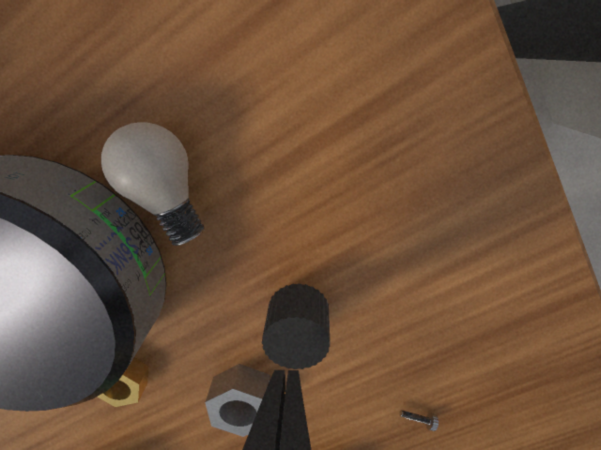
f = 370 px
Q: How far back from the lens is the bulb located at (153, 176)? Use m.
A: 0.104
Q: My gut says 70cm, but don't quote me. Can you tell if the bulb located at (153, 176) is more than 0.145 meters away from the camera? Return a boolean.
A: false
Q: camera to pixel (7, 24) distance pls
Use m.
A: 0.109
